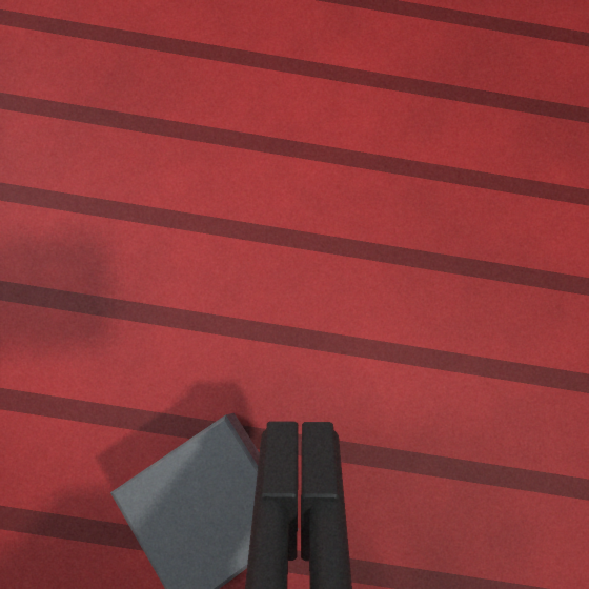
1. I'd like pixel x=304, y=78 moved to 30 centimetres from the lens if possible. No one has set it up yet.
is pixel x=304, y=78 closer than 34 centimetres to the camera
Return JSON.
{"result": true}
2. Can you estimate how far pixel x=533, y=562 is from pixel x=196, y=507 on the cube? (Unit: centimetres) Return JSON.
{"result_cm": 13}
